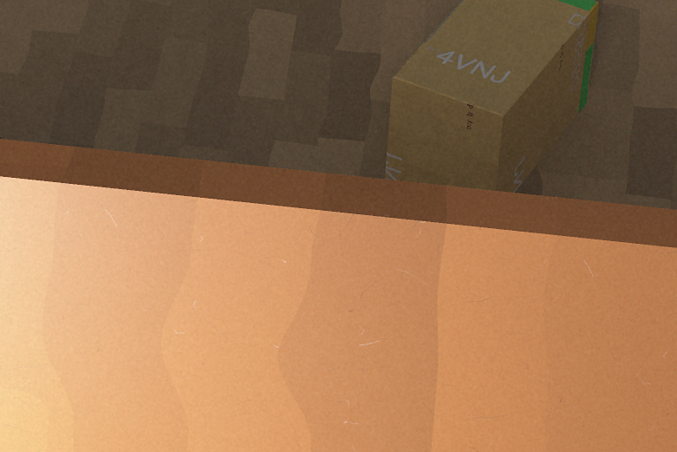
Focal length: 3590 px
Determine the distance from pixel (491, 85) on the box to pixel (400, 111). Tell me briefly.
Approximately 0.05 m.

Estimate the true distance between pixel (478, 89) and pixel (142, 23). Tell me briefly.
Just about 0.25 m.

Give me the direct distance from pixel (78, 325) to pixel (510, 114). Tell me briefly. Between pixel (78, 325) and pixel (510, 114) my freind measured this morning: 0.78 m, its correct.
You said it's 0.78 m.

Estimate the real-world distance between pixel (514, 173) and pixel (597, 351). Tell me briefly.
It comes to 0.82 m.

